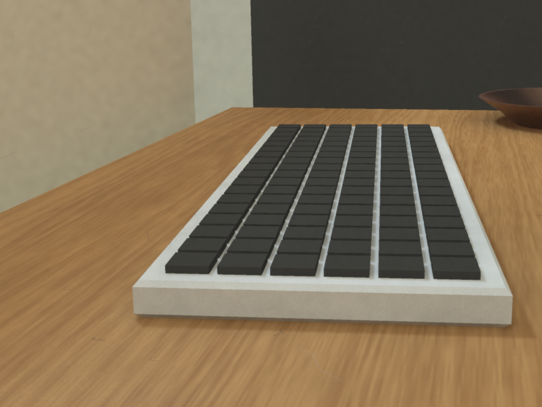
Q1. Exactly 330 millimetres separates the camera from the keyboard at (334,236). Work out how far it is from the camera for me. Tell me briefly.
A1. The depth is 330 millimetres.

